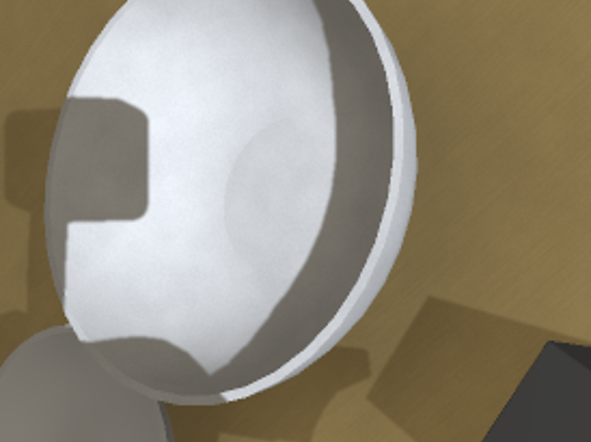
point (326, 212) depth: 12.5 inches.
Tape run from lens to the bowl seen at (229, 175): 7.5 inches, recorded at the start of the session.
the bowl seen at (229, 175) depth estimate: 7.5 inches.
